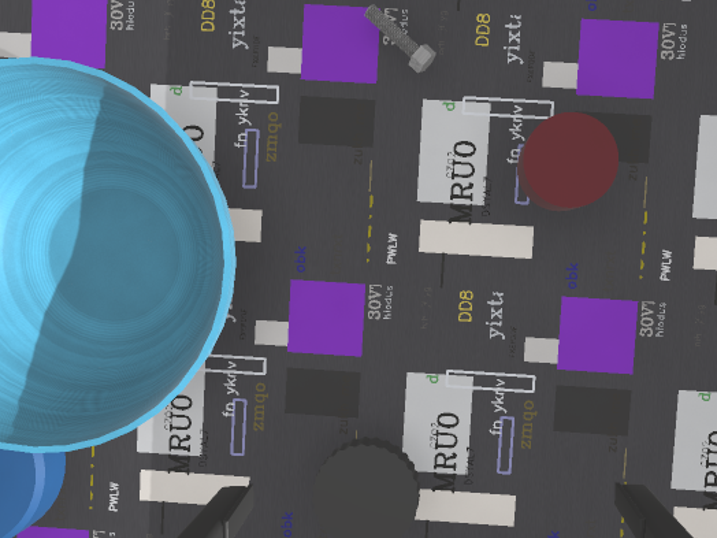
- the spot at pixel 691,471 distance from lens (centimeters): 31.2
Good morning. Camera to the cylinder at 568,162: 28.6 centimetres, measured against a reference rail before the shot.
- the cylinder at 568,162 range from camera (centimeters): 28.6
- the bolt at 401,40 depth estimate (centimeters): 32
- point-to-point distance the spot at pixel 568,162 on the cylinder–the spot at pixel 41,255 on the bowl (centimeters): 28.9
